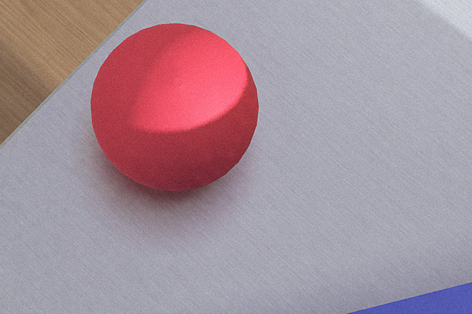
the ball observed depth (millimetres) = 447
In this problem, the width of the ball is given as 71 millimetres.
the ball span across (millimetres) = 71
